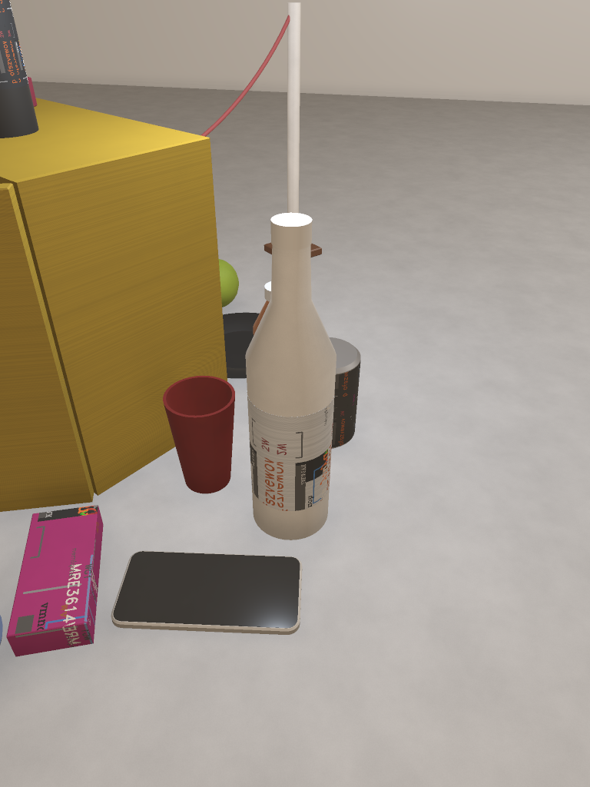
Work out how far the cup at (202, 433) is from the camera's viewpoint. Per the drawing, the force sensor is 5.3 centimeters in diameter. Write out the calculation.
Physical span ≈ 5.8 cm
Opposite edges: (172, 434), (232, 434)
Apparent span = 232 - 172 = 60 px
Focal length ≈ 600 px
Depth = focal length × physical span / apparent span = 600 × 5.8 / 60 = 58.0 cm
